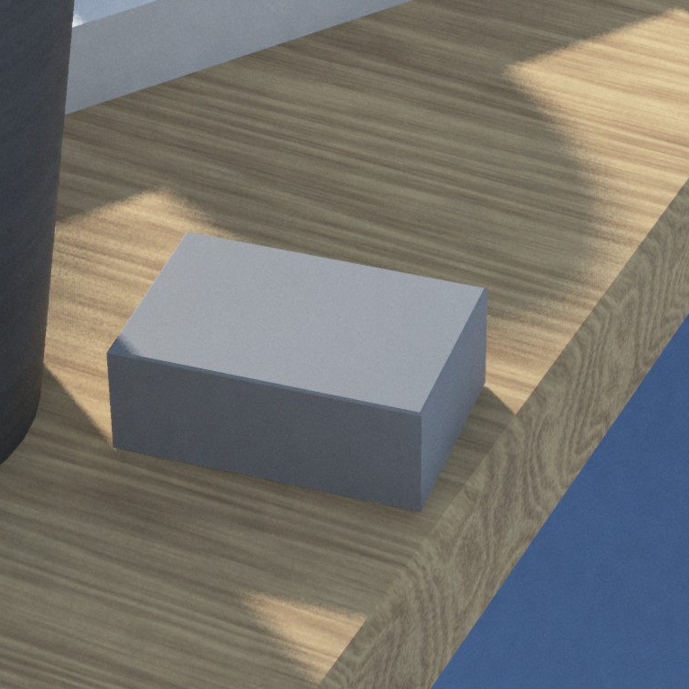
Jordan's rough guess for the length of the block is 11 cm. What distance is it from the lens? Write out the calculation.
Real size ≈ 5.6 cm
Opposite edges: (120, 330), (474, 404)
Size in pixels = √((474 - 120)² + (404 - 330)²) = 362 px
Focal length ≈ 3190 px
Depth = focal length · real size / size in pixels = 3190 · 5.6 / 362 = 49.3 cm
